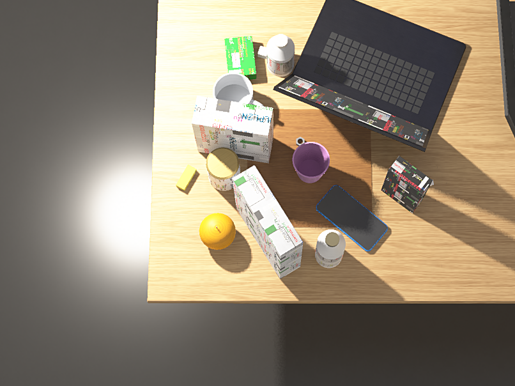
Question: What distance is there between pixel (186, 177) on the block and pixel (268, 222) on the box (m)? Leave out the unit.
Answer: 0.36

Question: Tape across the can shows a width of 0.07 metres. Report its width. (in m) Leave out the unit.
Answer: 0.07

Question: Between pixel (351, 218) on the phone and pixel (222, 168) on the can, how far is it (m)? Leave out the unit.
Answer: 0.31

